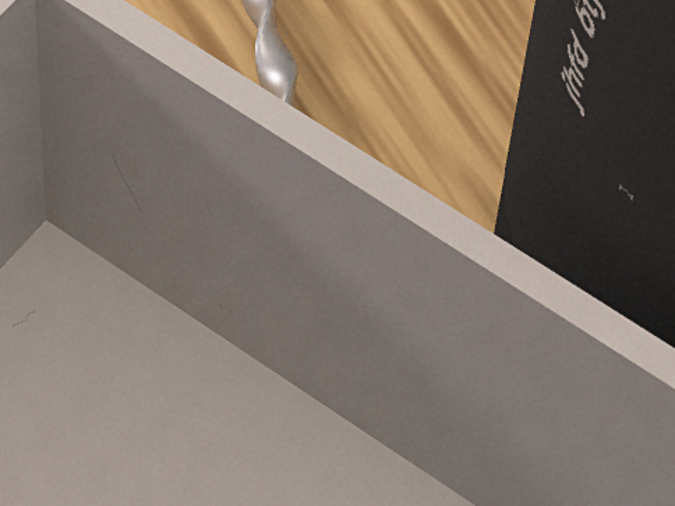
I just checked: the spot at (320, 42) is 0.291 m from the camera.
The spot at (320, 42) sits 0.291 m from the camera.
